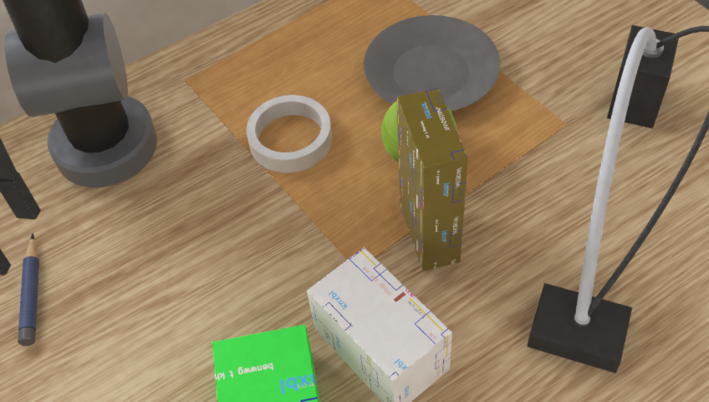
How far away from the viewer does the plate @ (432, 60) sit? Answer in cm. ~104.6 cm.
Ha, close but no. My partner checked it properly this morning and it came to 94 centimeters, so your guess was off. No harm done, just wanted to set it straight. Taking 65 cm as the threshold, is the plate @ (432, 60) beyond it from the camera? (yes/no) Yes.
